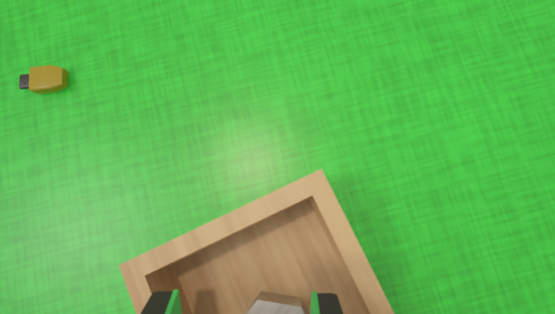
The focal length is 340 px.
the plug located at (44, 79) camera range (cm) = 18
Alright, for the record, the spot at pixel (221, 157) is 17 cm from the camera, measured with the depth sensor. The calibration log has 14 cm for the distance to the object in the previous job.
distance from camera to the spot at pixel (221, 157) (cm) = 17
